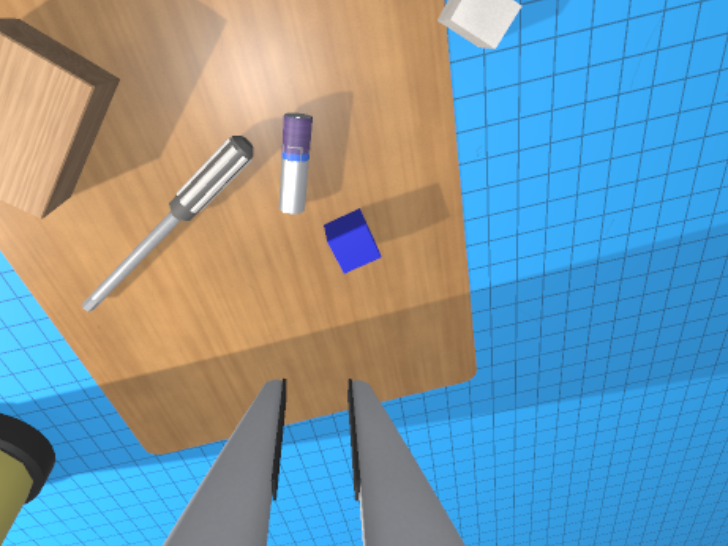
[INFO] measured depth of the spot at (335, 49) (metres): 0.191
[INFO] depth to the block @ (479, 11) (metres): 0.178
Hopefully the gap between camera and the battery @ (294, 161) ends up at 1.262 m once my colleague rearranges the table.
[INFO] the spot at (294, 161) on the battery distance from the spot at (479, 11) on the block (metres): 0.105
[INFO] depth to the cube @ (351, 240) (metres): 0.22
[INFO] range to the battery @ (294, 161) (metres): 0.201
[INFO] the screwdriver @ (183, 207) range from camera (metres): 0.203
